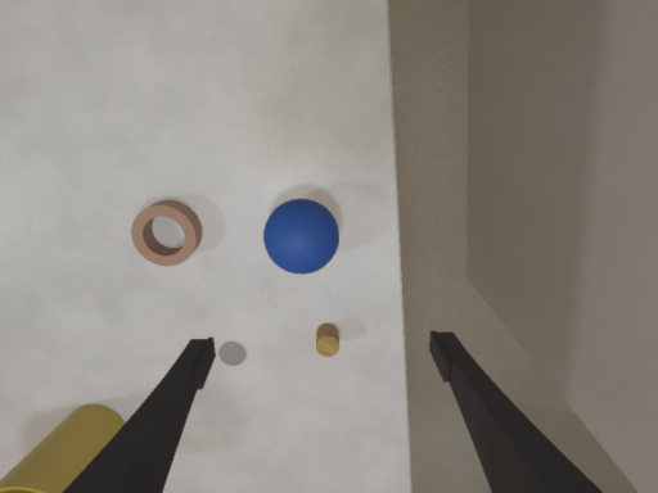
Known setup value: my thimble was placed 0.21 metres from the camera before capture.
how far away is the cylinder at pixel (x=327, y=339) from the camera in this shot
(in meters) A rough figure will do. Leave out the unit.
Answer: 0.35
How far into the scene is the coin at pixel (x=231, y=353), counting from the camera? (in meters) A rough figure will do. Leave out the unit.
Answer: 0.38
